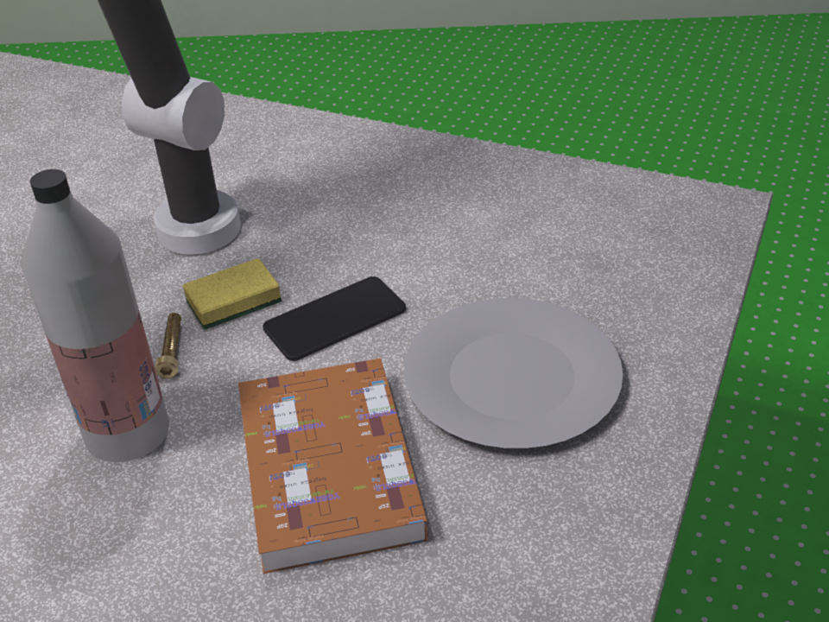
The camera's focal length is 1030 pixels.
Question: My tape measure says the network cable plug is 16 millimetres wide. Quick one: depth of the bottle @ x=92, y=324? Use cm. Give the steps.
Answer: True size ≈ 8.6 cm
Opposite edges: (44, 329), (136, 299)
Size in the image = √((136 - 44)² + (329 - 299)²) = 97 px
Distance from the camera = focal length × true size / size in the image = 1030 × 8.6 / 97 = 91.3 cm
